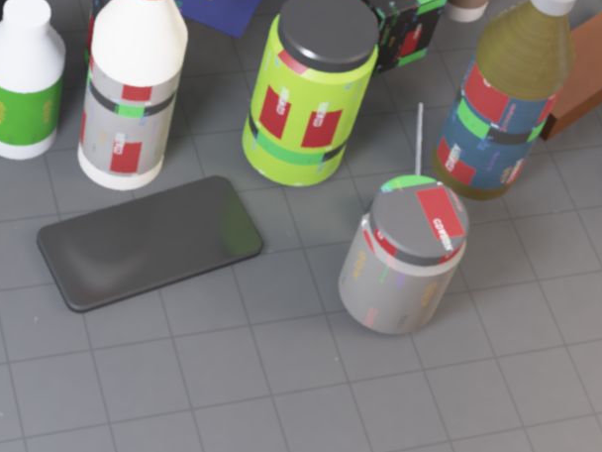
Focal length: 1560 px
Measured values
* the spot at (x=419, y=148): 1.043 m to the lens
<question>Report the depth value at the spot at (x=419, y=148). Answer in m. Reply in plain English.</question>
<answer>Depth: 1.043 m.</answer>
